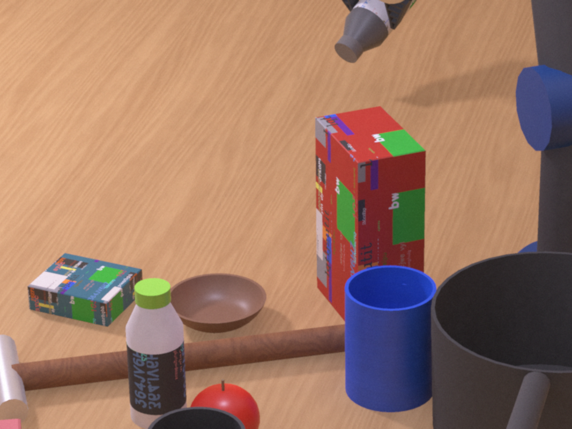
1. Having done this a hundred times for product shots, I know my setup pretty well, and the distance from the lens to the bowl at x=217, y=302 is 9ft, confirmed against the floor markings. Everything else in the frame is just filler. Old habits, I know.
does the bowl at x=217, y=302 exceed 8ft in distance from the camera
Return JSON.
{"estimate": true}
